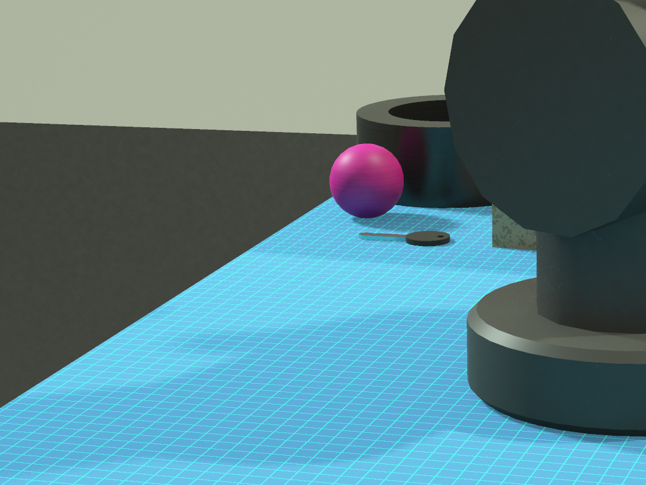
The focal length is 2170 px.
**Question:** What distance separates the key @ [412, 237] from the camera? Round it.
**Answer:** 1.19 metres.

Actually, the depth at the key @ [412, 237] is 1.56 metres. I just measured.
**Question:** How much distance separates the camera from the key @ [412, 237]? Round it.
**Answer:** 1.56 metres.

